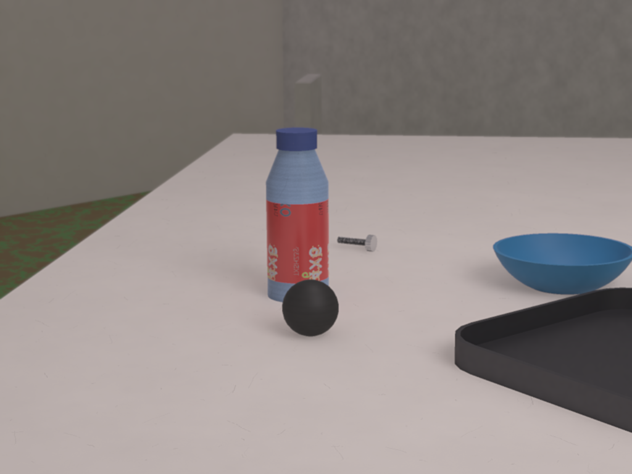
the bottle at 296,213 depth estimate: 87.9 cm.
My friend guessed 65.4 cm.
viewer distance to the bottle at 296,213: 87.9 cm.
